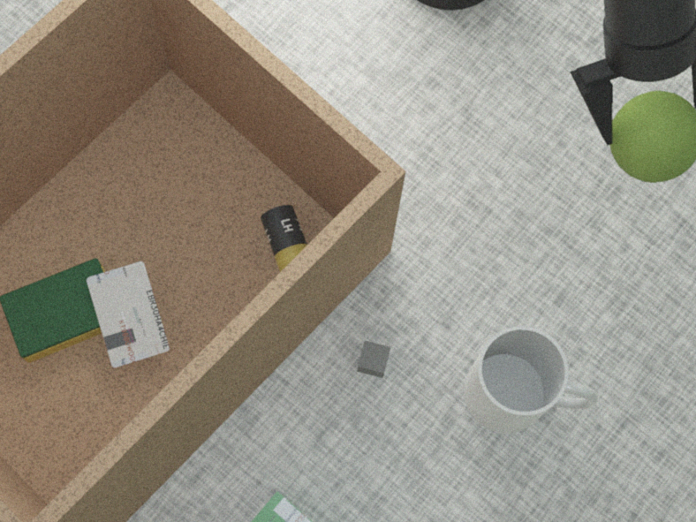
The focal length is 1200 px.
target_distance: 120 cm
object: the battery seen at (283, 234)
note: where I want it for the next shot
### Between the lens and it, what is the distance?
111 cm

